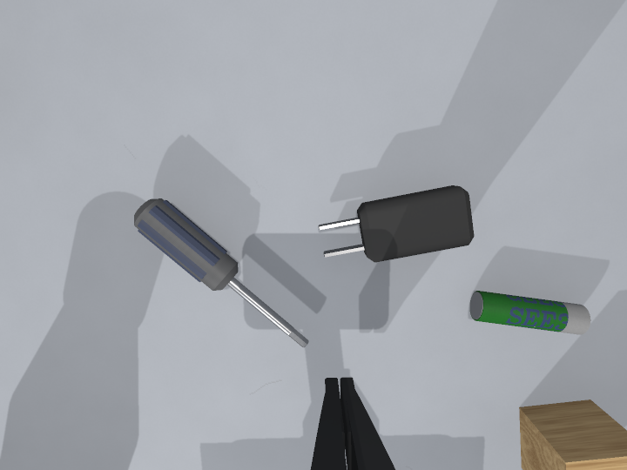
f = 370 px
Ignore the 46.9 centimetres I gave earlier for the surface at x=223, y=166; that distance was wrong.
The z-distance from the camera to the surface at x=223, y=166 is 17 centimetres.
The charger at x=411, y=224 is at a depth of 15.5 centimetres.
